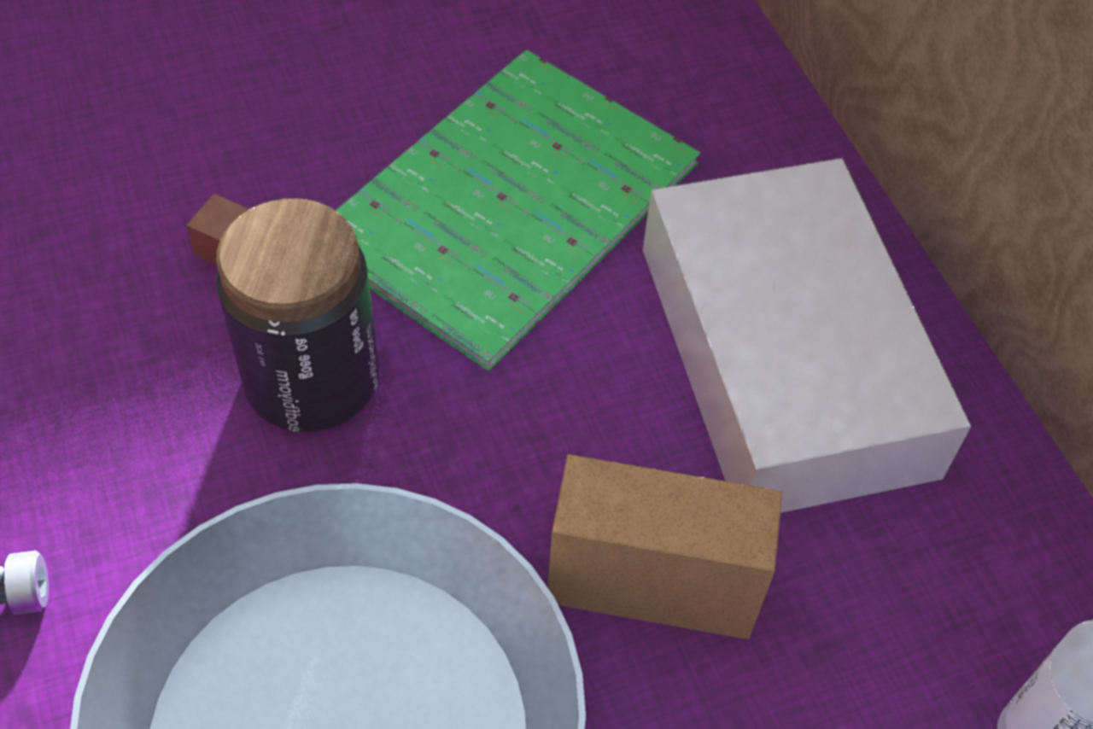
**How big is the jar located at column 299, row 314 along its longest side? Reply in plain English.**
Probably 13.3 cm.

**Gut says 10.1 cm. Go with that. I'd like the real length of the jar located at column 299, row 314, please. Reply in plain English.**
close to 13.3 cm

